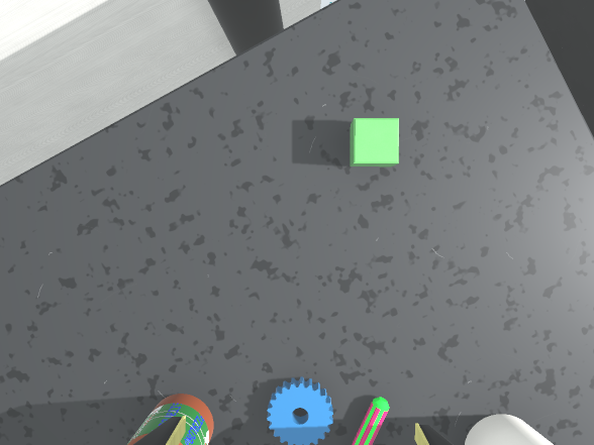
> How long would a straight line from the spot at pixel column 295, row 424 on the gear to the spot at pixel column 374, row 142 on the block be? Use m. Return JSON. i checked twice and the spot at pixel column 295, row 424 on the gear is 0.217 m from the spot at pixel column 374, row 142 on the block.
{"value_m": 0.217}
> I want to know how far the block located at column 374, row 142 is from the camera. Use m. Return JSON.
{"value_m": 0.319}
